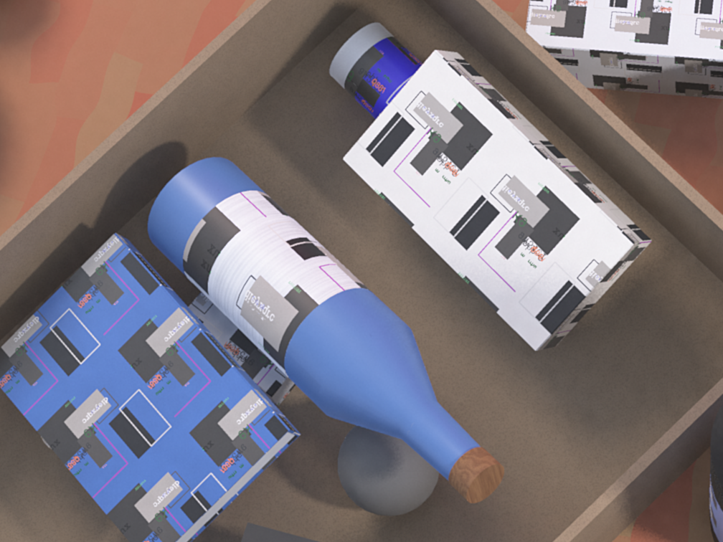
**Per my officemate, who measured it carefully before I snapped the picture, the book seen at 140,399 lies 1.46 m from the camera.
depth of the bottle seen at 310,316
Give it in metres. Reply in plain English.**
The camera is 1.4 m from the bottle seen at 310,316.

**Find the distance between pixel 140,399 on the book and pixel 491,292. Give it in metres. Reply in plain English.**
It comes to 0.21 m.

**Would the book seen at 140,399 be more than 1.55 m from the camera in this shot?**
no

